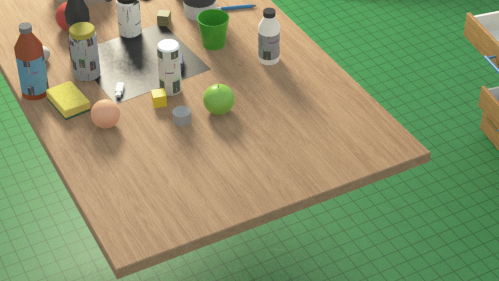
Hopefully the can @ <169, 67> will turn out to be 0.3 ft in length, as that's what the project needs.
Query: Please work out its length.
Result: 0.5 ft
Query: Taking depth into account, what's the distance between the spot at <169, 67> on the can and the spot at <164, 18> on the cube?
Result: 1 ft
